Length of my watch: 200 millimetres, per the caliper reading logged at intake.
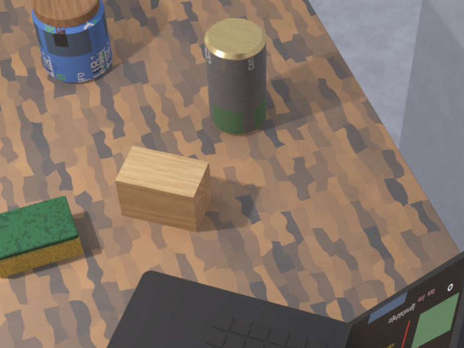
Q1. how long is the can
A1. The longest visible dimension of the can is 131 millimetres.

